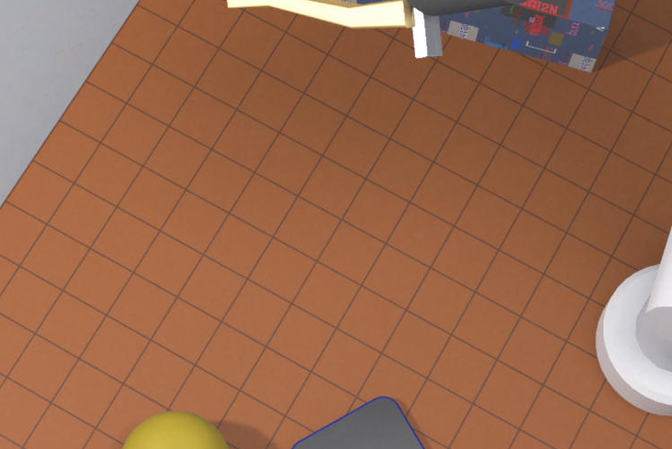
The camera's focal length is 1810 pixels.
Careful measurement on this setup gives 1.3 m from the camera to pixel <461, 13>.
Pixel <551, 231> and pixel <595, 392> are 0.12 m apart.
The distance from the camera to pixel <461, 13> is 1.3 m.
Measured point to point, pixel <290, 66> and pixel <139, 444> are 0.317 m apart.
